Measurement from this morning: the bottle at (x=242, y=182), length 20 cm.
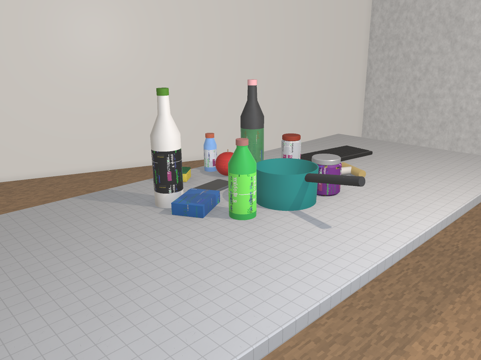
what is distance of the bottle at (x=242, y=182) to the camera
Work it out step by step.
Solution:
Physical size ≈ 20.0 cm (given)
Edge pixels: (242, 138), (242, 220)
Apparent size = 220 - 138 = 82 px
Focal length ≈ 420 px
Distance = focal length × physical size / apparent size = 420 × 20.0 / 82 = 102.4 cm
